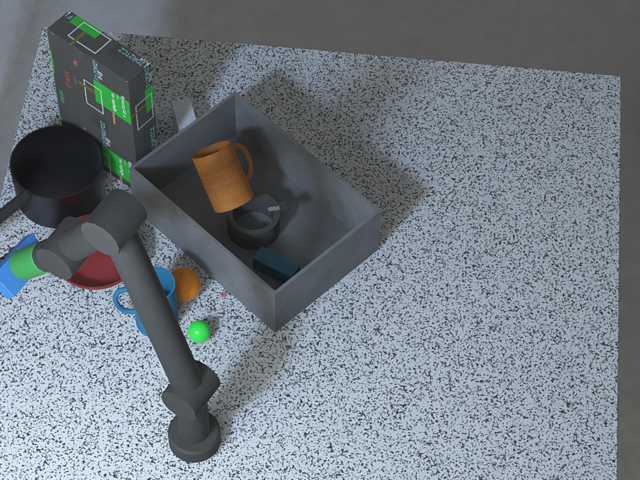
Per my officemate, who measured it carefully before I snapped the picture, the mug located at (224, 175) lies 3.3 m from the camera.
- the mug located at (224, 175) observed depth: 3.3 m
